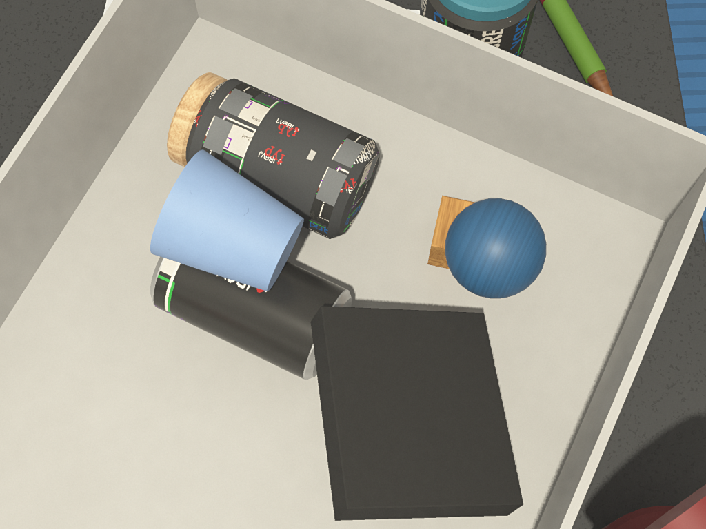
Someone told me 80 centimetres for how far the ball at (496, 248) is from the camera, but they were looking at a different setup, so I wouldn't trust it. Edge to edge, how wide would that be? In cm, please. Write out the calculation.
Distance: about 69.5 cm
Edges: (445, 248), (546, 248)
Apparent size = 546 - 445 = 101 px
Focal length: about 1090 px
Actual size = distance * apparent size / focal length = 69.5 * 101 / 1090 = 6.4 cm
